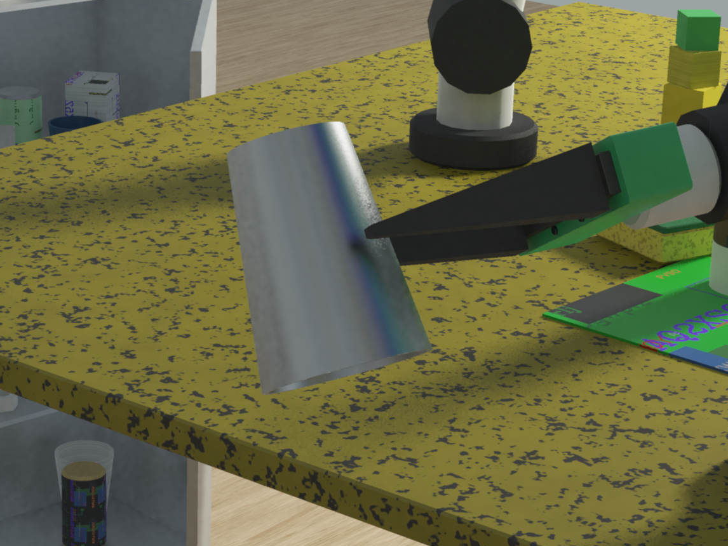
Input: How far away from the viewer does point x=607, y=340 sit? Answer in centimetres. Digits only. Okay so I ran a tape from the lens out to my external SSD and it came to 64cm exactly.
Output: 168.3
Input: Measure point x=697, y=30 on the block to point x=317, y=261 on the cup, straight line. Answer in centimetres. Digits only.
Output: 126.1
